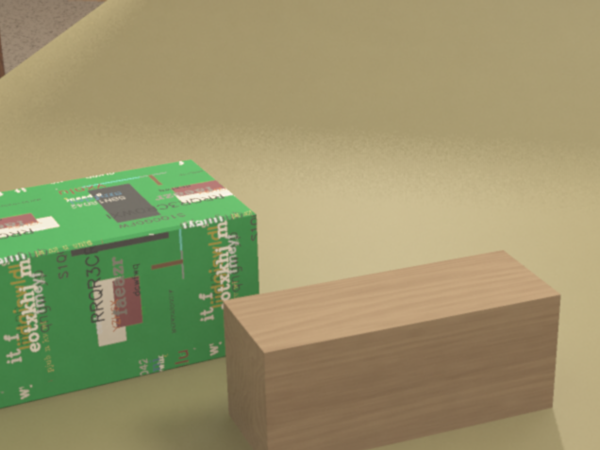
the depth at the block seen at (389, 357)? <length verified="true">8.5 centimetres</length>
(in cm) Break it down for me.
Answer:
Real size = 8.5 cm (given)
Edges: (228, 389), (557, 329)
Size in pixels = √((557 - 228)² + (389 - 329)²) = 334 px
Focal length ≈ 1420 px
Depth = focal length × real size / size in pixels = 1420 × 8.5 / 334 = 36.1 cm
